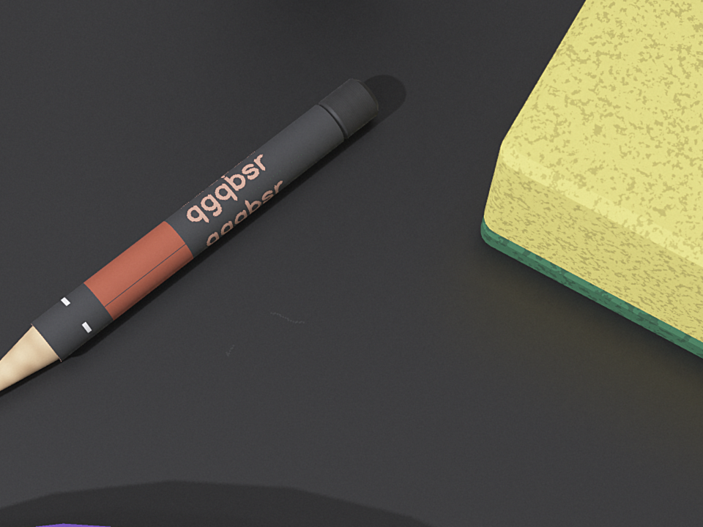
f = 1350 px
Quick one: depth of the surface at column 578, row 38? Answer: about 8.8 in
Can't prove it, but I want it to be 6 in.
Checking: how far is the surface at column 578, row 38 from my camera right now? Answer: about 8.8 in
